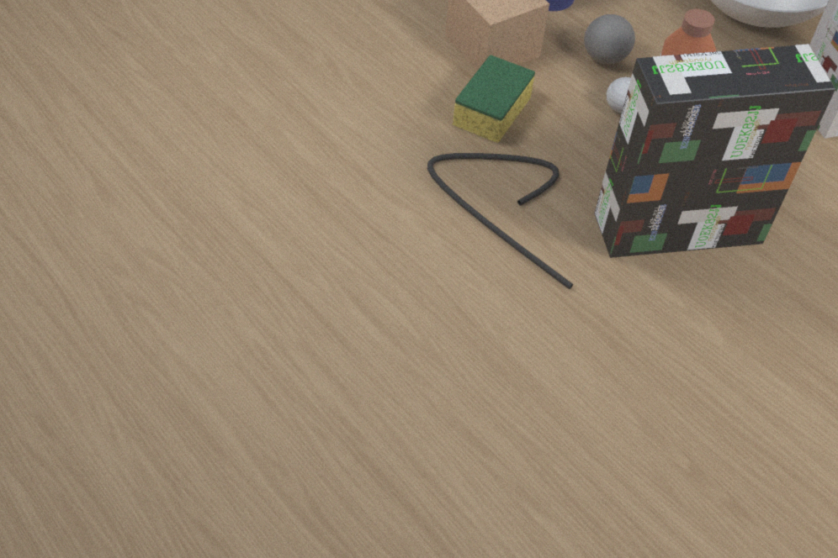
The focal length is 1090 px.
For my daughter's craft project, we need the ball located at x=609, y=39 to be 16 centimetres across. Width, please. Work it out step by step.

Depth: about 122.9 cm
Opposite edges: (584, 39), (634, 39)
Size in pixels = 634 - 584 = 50 px
Physical size = depth * size in pixels / focal length = 122.9 * 50 / 1090 = 5.6 cm
